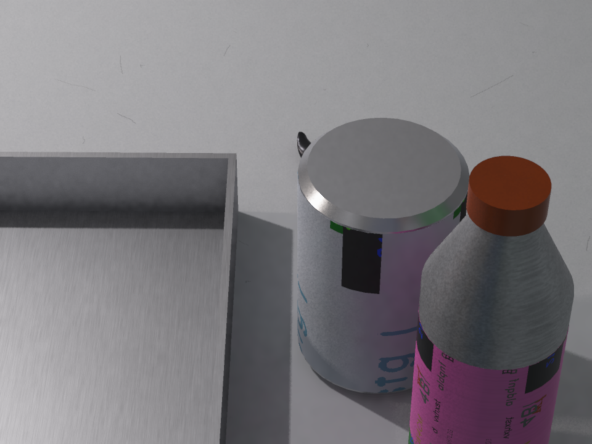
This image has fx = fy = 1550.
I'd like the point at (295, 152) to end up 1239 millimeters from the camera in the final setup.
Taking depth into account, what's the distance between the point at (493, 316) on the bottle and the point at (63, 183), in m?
0.292

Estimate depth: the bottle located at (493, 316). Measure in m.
0.577

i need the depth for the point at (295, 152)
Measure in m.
0.842

